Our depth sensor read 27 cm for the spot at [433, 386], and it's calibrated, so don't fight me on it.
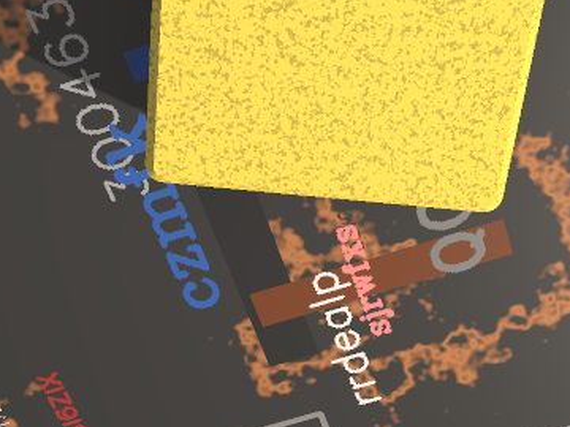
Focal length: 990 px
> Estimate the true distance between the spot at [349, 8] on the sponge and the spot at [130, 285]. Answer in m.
0.103
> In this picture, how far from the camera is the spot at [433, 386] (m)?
0.27
